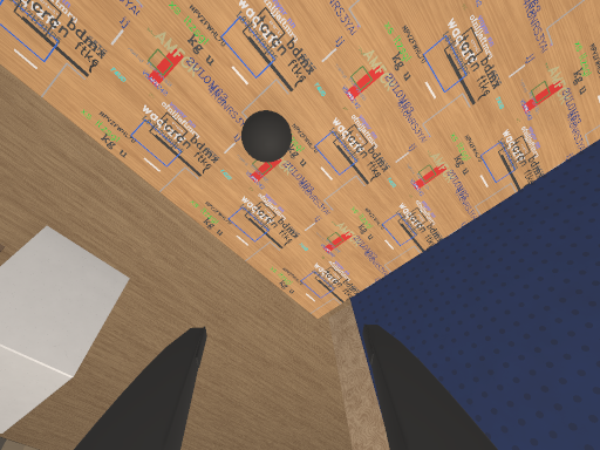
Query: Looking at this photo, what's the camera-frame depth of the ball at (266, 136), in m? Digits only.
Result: 0.372
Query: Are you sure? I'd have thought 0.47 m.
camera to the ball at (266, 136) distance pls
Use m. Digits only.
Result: 0.372
